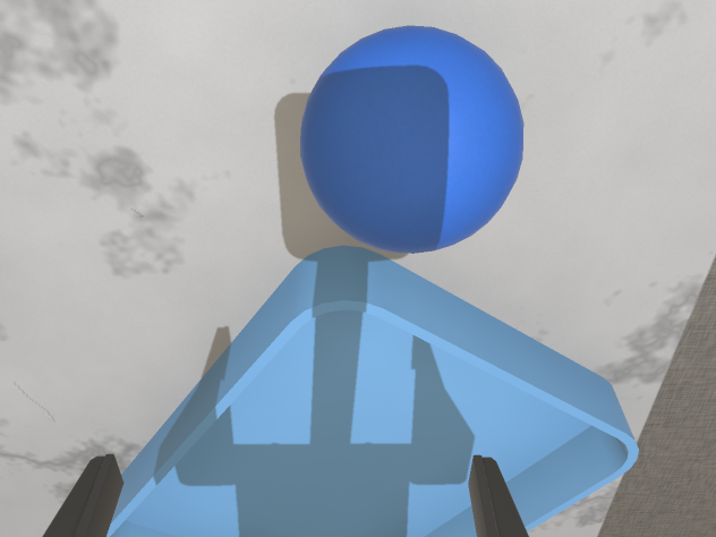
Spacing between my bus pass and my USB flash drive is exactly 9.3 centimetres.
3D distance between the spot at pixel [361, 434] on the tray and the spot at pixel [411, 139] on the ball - 18 centimetres.
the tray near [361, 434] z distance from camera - 28.7 centimetres.
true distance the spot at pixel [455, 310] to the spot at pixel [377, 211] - 9.4 centimetres.
